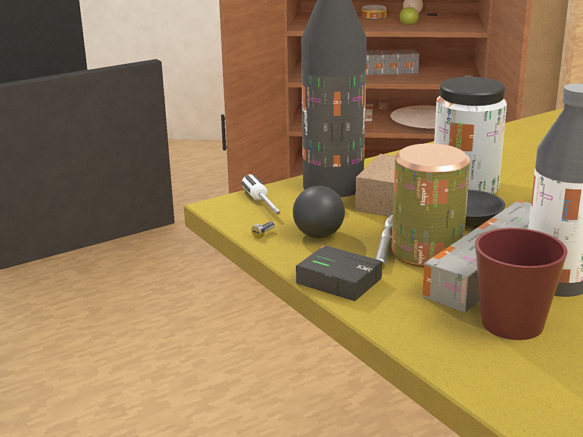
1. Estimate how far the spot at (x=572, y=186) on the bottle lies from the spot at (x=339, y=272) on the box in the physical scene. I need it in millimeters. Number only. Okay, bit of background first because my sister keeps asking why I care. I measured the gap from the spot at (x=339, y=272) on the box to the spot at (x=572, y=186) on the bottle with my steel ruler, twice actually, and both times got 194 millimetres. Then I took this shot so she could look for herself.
194
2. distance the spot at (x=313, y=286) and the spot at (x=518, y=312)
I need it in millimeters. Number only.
172
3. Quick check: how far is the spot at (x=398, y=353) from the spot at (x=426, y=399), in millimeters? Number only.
42
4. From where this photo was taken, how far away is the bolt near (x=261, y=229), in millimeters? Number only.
789
